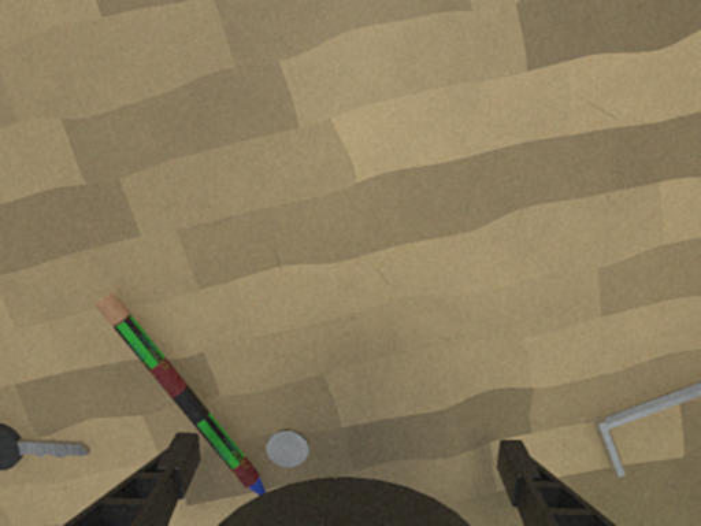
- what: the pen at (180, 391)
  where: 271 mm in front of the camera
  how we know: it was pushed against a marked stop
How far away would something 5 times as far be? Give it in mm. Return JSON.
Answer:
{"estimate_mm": 1355}
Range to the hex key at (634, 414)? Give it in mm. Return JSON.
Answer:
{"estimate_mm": 277}
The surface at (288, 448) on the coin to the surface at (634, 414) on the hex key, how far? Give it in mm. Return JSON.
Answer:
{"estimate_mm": 202}
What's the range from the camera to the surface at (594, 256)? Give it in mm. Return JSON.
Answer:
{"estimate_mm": 255}
